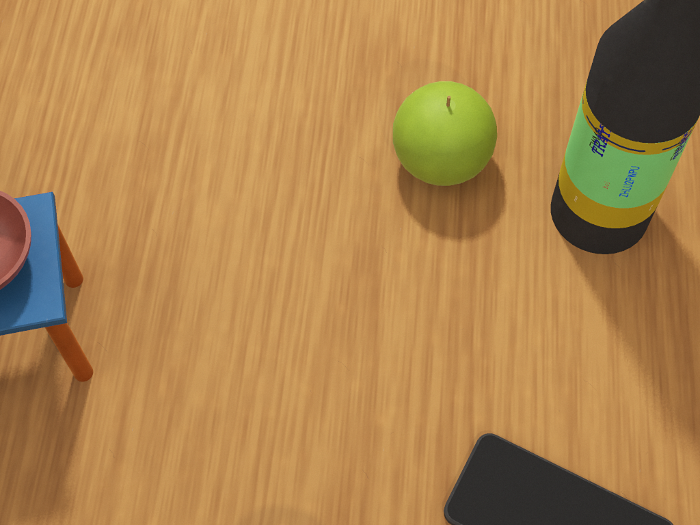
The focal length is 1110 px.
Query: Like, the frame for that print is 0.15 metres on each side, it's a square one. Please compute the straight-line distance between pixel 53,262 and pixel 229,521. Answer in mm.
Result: 209 mm
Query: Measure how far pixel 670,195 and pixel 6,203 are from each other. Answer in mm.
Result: 496 mm
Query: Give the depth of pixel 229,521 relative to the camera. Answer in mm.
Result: 747 mm
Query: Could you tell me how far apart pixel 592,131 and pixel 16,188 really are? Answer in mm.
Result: 446 mm
